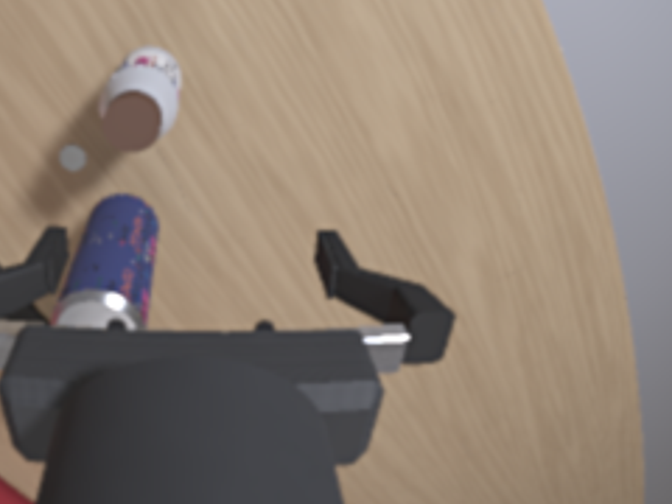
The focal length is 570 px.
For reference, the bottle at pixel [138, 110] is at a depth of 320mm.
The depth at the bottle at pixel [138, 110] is 320mm.
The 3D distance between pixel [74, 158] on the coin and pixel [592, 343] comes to 676mm.
